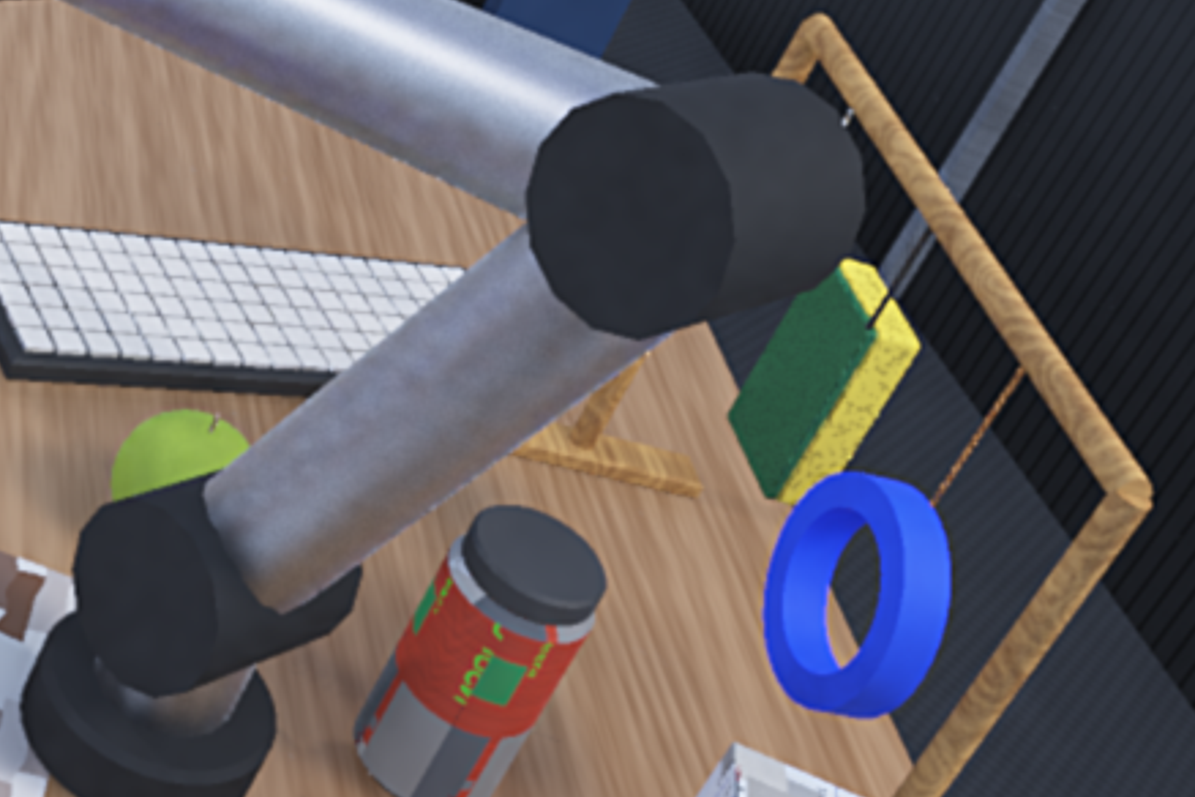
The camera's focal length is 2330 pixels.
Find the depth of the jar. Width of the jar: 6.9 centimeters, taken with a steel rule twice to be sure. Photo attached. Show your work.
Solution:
True size = 6.9 cm, as given
Opposite edges: (413, 620), (546, 700)
Size in the image = √((546 - 413)² + (700 - 620)²) = 155 px
Distance from the camera = focal length · true size / size in the image = 2330 · 6.9 / 155 = 103.7 cm
